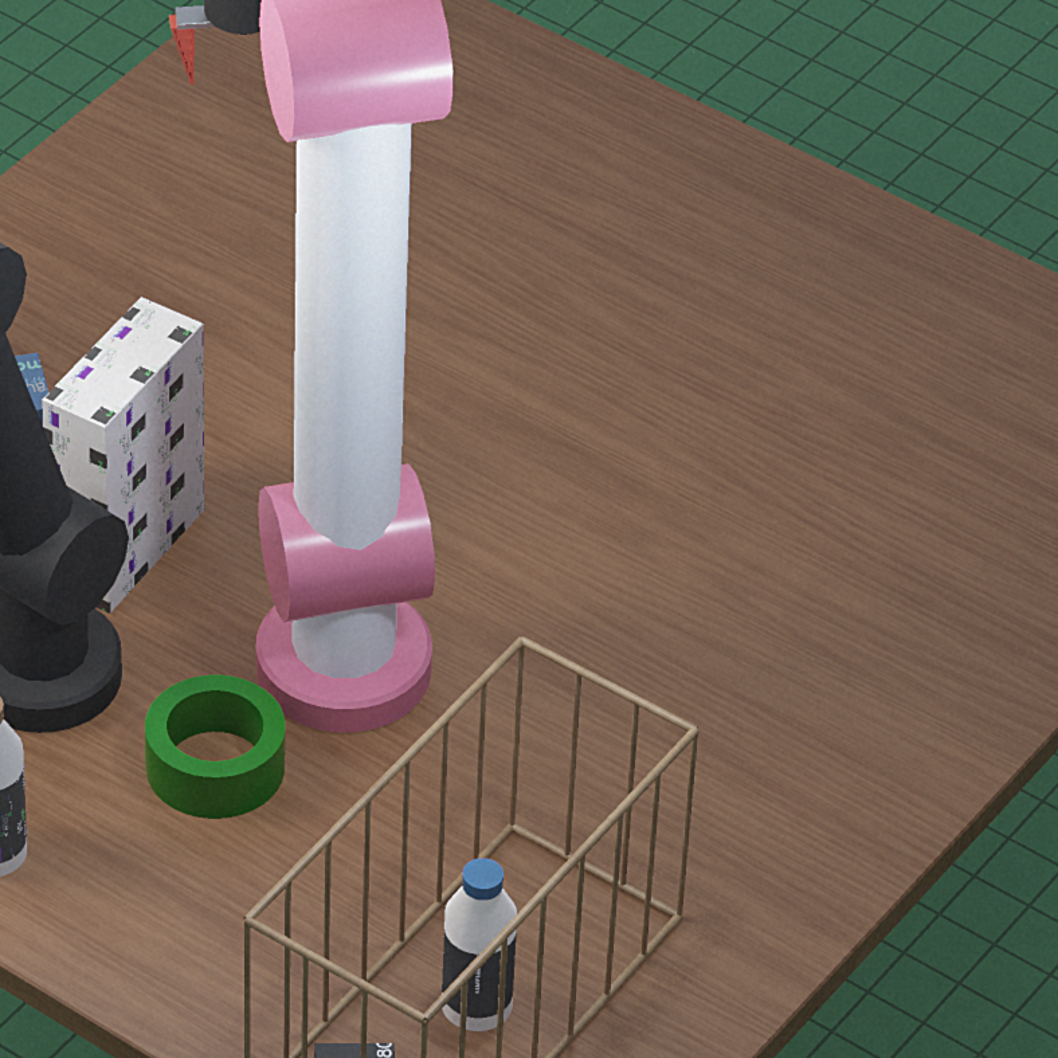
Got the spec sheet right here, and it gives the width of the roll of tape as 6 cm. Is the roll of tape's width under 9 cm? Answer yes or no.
yes
